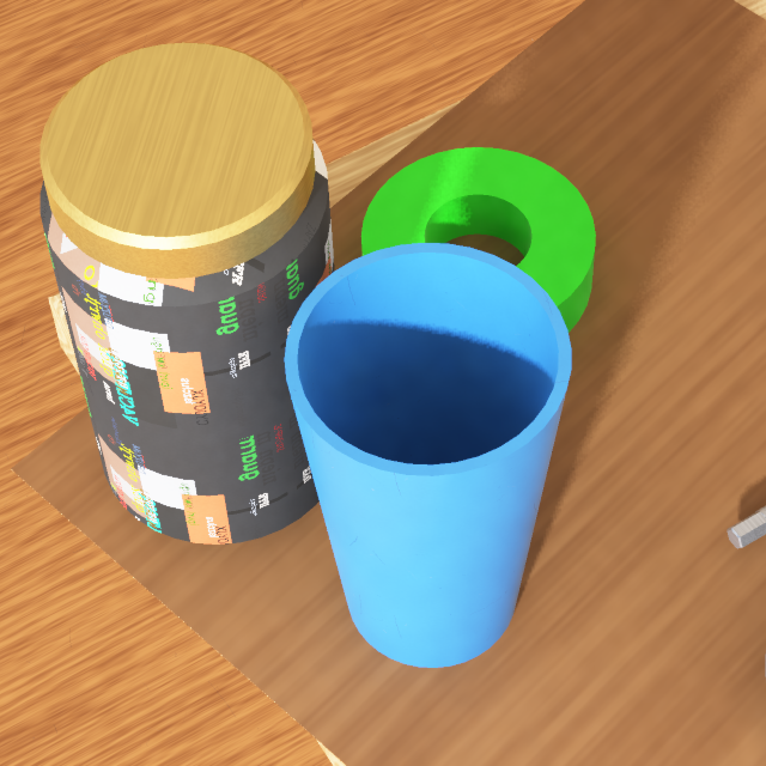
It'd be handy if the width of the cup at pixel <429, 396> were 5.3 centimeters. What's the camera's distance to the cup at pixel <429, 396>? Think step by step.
Actual span ~ 6.2 cm
Edges: (299, 423), (543, 481)
Span in pixels = sqrt((543 - 299)**2 + (481 - 423)**2) = 251 px
Focal length ~ 2130 px
Depth = focal length * actual span / span in pixels = 2130 * 6.2 / 251 = 52.6 cm
